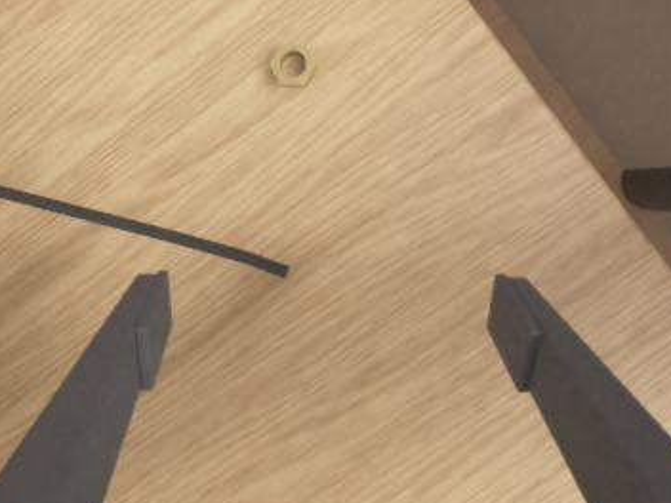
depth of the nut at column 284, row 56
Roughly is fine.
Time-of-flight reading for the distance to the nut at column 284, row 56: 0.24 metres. The distance between the lens and the nut at column 284, row 56 is 0.24 metres.
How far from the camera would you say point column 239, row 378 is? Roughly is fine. The distance from the camera to point column 239, row 378 is 0.26 metres.
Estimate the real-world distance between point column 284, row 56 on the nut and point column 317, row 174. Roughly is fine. The distance from point column 284, row 56 on the nut to point column 317, row 174 is 0.05 metres.
